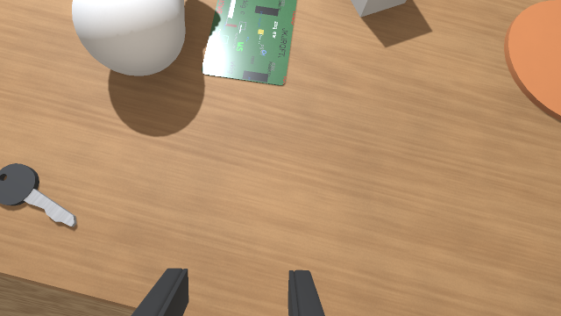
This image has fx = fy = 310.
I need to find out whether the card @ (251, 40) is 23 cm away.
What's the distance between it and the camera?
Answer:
roughly 20.3 cm
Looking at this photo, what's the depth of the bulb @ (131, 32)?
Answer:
roughly 14.8 cm
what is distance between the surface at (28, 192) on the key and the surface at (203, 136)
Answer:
roughly 9.7 cm
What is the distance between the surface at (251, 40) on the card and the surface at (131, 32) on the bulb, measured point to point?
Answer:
roughly 7.8 cm
